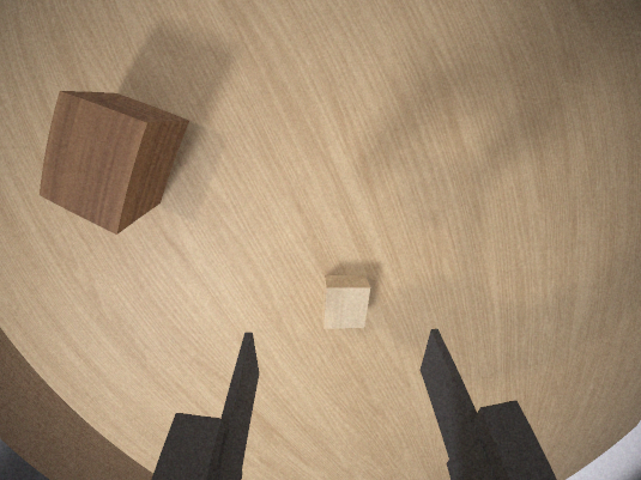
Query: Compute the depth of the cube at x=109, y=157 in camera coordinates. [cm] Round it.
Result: Around 12 centimeters
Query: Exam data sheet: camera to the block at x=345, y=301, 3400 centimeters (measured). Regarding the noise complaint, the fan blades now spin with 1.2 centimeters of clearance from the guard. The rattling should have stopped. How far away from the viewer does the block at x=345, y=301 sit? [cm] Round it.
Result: Roughly 20 centimeters. The 3400 centimeters figure must have the wrong number or unit.
